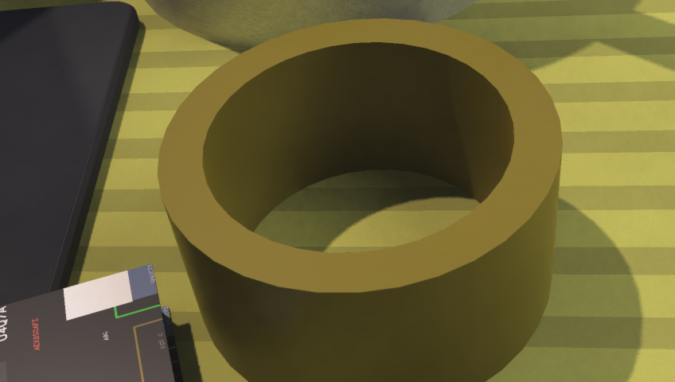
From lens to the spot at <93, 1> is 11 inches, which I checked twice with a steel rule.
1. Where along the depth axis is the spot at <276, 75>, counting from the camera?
The depth is 7.5 inches.
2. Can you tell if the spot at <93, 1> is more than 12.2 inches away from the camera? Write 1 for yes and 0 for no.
0
